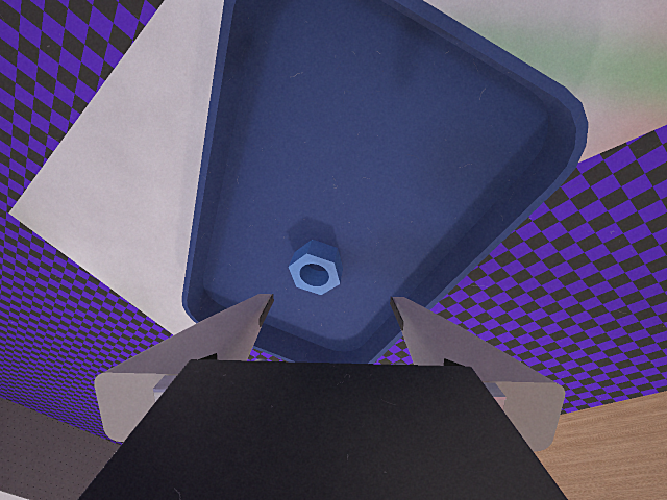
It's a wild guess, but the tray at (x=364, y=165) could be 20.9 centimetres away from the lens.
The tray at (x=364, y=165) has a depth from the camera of 19 centimetres.
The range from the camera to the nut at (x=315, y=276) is 24.5 centimetres.
